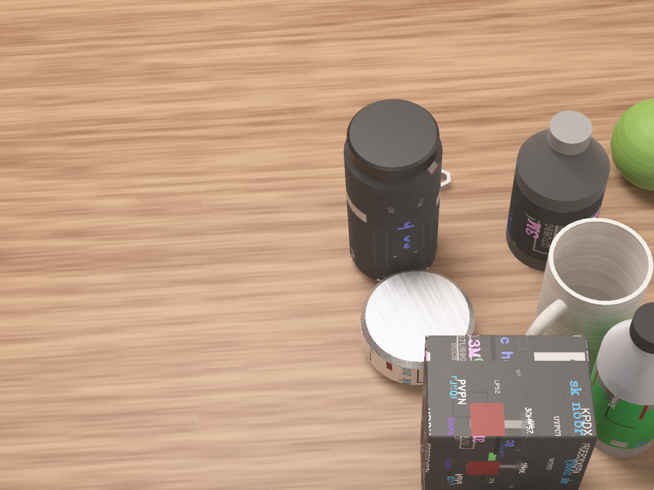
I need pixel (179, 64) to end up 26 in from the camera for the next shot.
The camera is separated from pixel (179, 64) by 40.1 in.
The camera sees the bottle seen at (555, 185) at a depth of 31.3 in.
